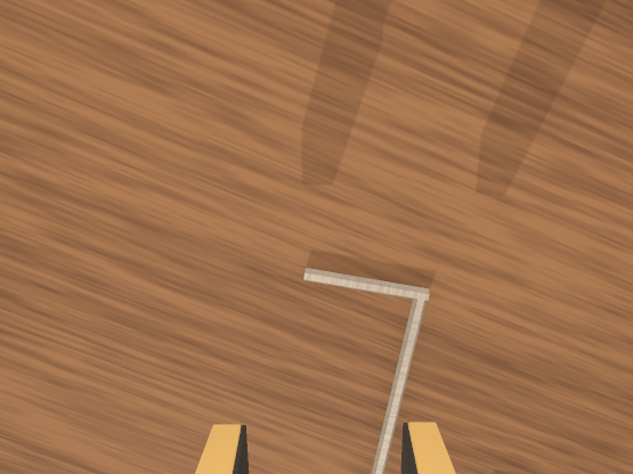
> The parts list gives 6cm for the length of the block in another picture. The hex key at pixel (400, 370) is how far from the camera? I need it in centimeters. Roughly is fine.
14cm from the camera.
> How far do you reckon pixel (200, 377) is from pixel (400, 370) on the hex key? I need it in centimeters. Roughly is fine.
About 5cm.
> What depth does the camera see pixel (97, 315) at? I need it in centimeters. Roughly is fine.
The depth is 15cm.
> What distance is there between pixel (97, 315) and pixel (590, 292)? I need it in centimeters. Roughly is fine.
approx 11cm
